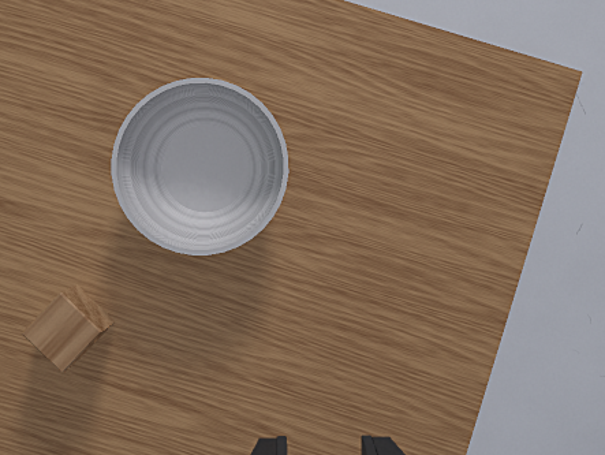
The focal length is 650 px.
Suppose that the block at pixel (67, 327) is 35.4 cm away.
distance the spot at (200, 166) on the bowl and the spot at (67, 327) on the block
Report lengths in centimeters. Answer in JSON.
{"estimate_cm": 11.7}
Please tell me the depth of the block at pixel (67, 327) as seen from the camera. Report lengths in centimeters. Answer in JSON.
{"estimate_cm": 35.4}
